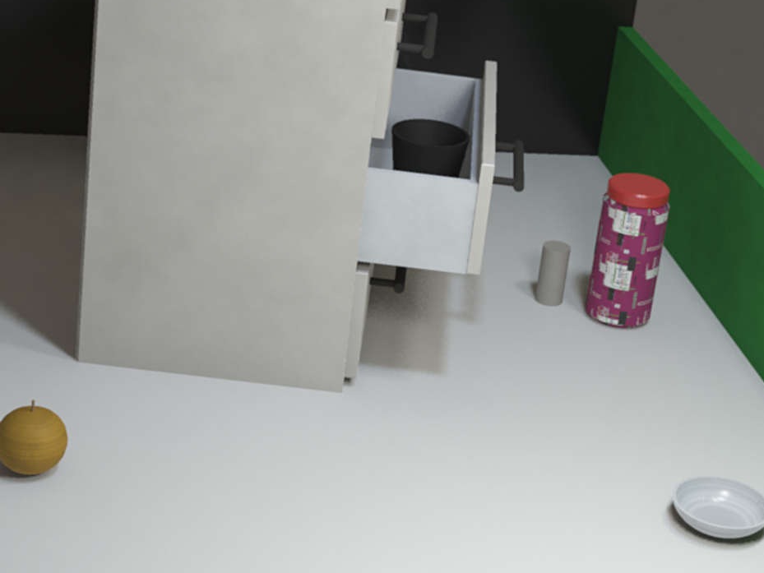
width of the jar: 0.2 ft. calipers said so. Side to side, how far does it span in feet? 0.2 ft
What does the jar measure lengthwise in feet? 0.5 ft
